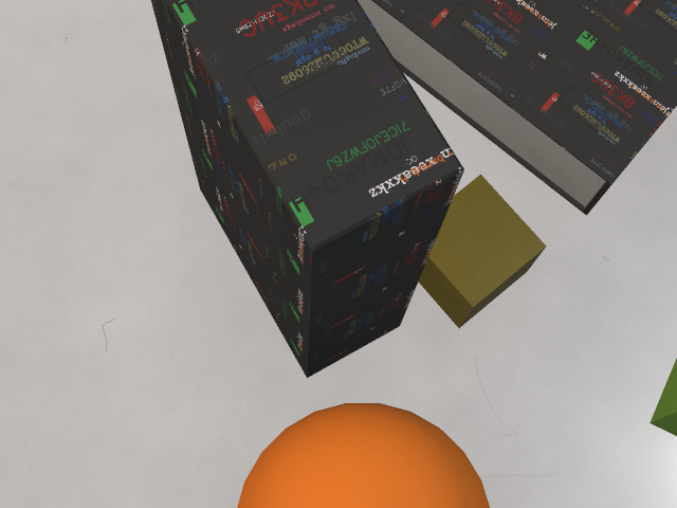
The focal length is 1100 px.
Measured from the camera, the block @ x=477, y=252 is 0.383m away.
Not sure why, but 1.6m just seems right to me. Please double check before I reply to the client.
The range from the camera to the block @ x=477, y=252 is 0.383m.
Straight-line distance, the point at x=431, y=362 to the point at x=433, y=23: 0.124m.
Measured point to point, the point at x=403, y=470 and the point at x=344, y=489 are 0.018m apart.
